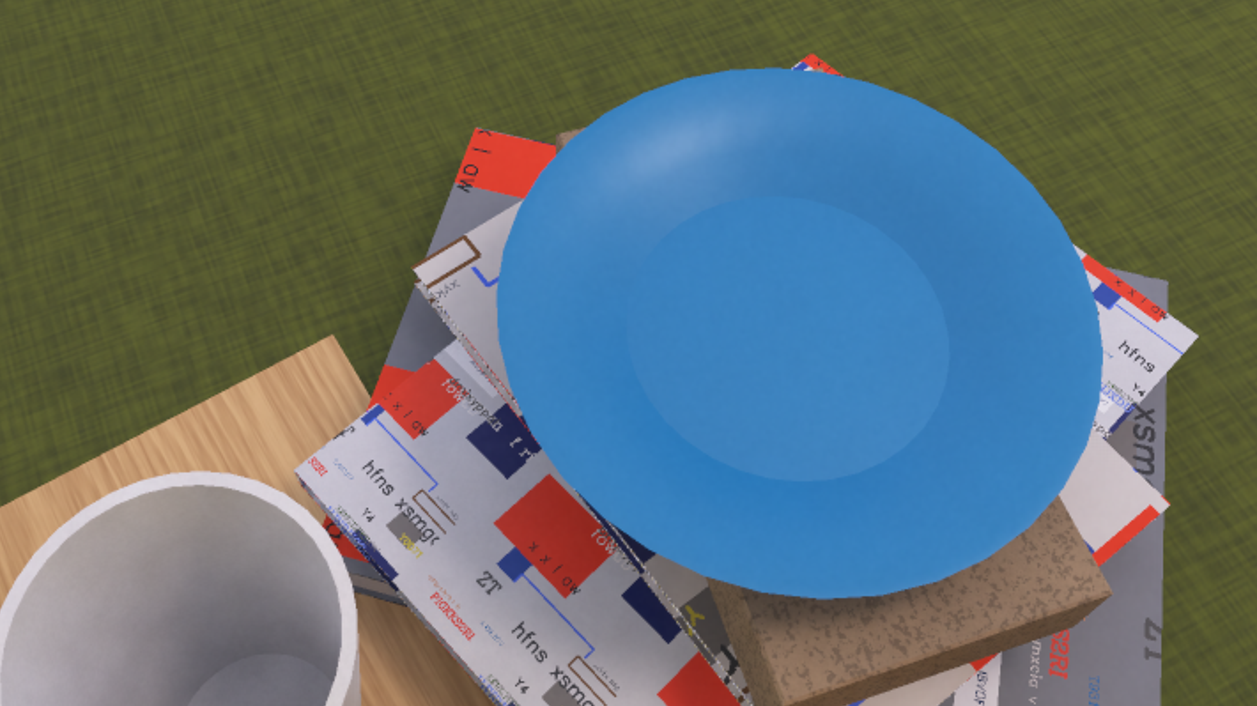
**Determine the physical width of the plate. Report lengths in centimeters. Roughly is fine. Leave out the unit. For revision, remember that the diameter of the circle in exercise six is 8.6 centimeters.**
14

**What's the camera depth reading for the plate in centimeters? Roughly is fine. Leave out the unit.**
32

